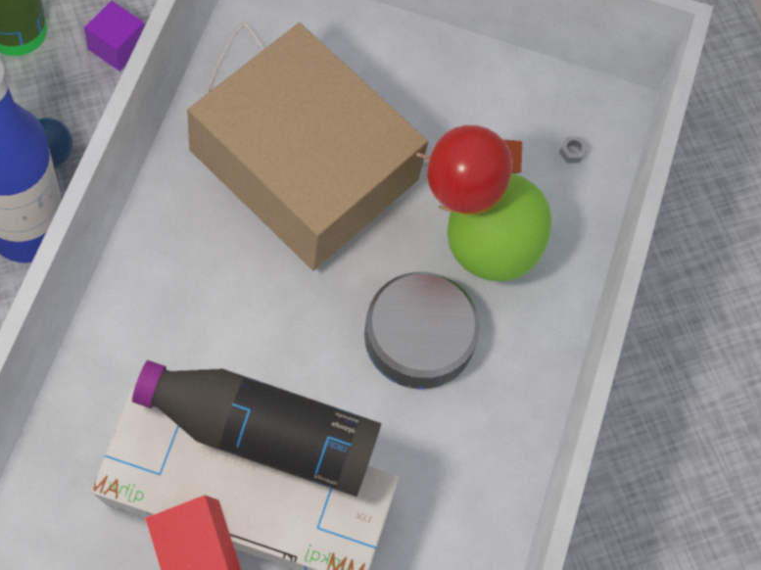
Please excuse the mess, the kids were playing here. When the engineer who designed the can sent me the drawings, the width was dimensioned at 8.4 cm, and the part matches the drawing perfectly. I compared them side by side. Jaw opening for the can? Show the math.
Real size ~ 8.4 cm (as stated)
There's nothing to calculate: the width is 8.4 cm.
